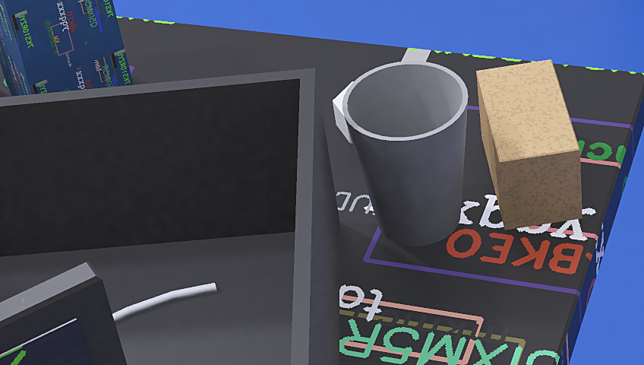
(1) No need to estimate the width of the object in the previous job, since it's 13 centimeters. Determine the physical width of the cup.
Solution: approximately 6 centimeters
